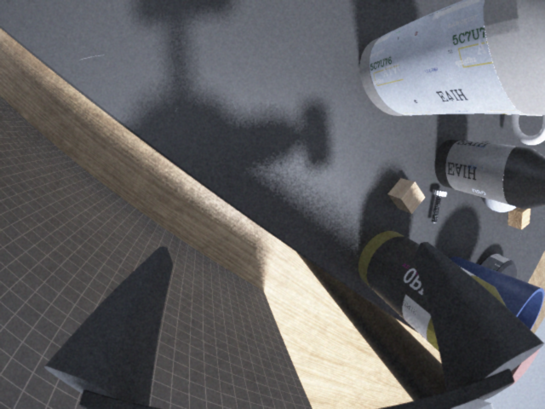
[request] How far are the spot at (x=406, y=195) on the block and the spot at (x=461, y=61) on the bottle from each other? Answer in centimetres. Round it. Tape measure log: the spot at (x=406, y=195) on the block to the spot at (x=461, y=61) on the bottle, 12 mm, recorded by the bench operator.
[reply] It looks closer to 12 cm, so I'd double-check that 12 mm.
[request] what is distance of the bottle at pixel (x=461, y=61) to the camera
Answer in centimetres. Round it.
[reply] 10 cm
